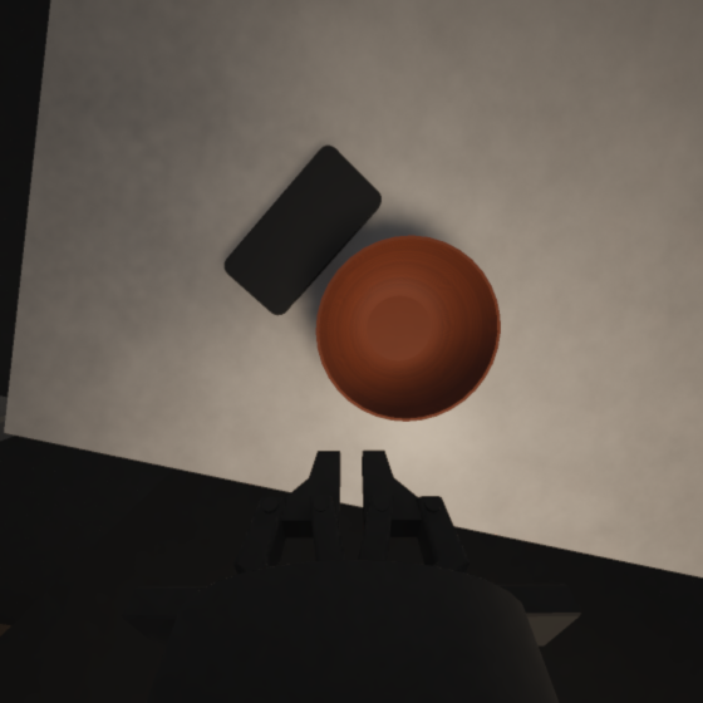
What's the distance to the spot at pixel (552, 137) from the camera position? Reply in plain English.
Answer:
Looks like 31.1 centimetres.
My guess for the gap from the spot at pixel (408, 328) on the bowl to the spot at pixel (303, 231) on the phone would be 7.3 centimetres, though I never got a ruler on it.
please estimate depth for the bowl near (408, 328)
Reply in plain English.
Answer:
That's 32.9 centimetres.
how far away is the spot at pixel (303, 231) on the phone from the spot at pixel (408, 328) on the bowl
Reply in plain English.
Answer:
That's roughly 14.4 centimetres.
